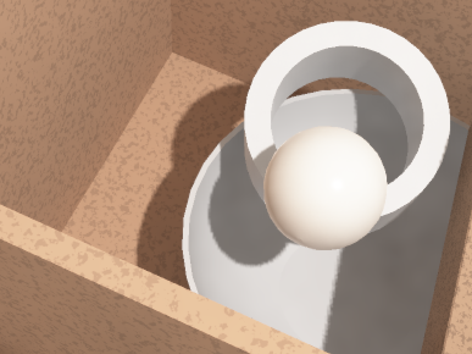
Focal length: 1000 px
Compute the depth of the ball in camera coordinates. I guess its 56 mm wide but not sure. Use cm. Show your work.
Real span ≈ 5.5 cm
Edge pixels: (281, 231), (368, 144)
Span in pixels = sqrt((368 - 281)^2 + (231 - 144)^2) = 123 px
Distance = focal length * real span / span in pixels = 1000 * 5.5 / 123 = 44.7 cm
